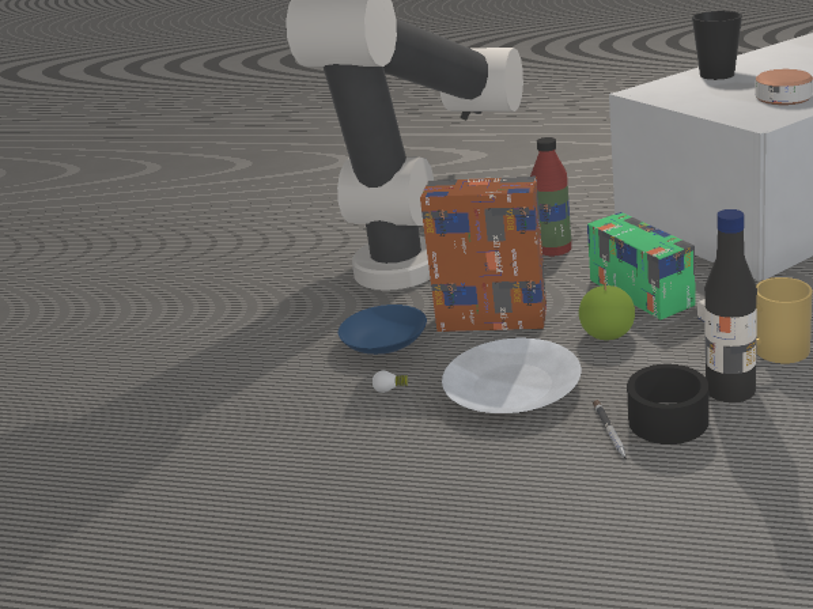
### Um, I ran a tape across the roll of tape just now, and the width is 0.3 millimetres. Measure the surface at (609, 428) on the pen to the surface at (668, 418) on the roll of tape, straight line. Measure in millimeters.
75 millimetres

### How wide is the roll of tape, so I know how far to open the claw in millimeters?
Roughly 88 millimetres. The 0.3 millimetres figure must have the wrong number or unit.

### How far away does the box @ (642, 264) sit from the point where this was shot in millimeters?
1380 millimetres

